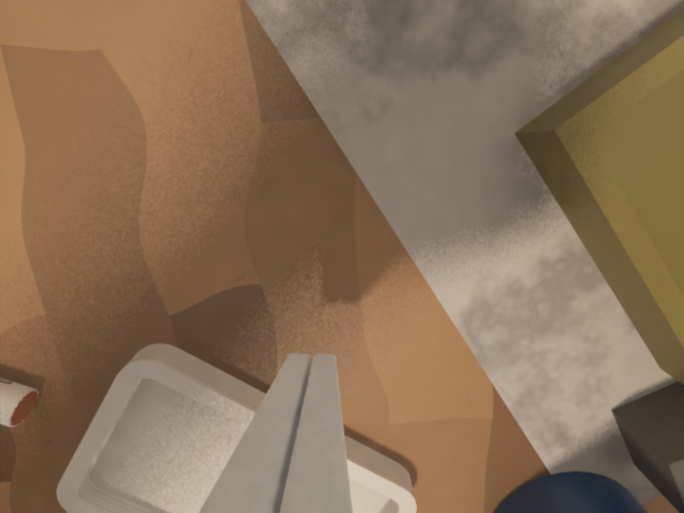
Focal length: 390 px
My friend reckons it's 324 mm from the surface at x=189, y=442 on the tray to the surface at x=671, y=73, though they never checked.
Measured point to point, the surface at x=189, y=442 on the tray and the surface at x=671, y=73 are 202 mm apart.
